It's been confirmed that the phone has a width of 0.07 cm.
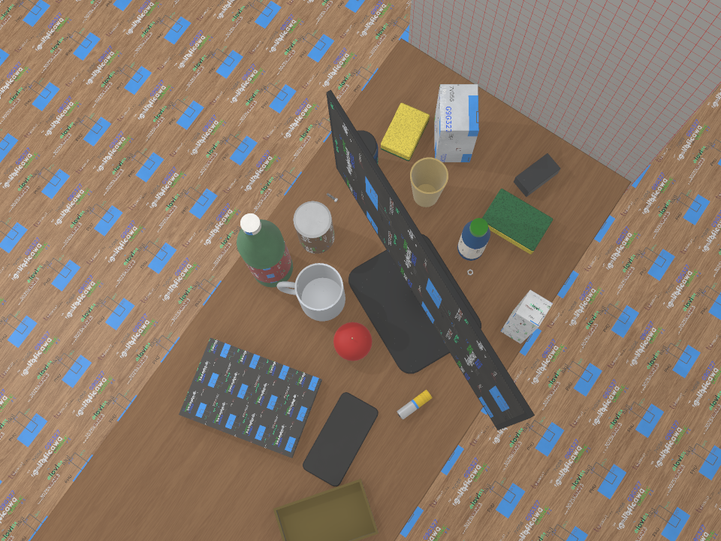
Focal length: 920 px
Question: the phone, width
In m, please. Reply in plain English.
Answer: It looks closer to 0.07 m, so I'd double-check that 0.07 cm.

